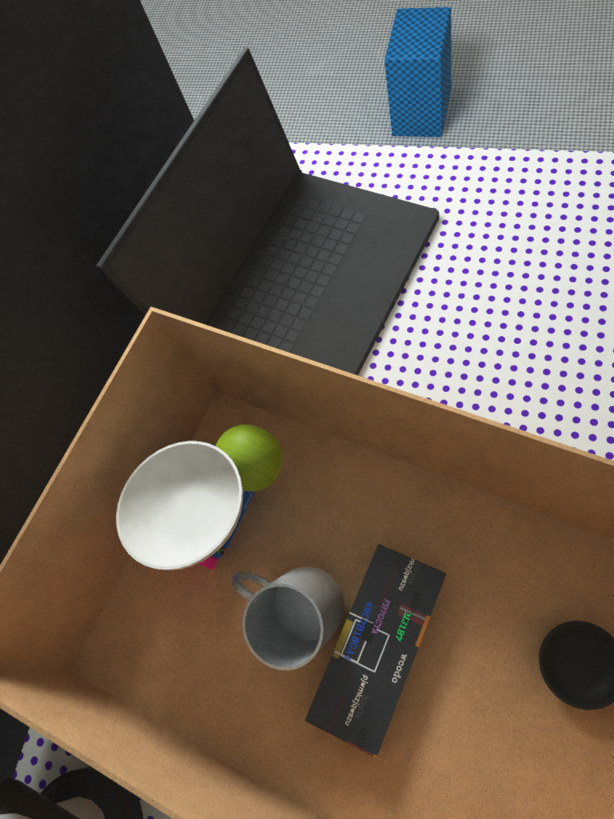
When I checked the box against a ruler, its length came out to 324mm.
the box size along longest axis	324mm
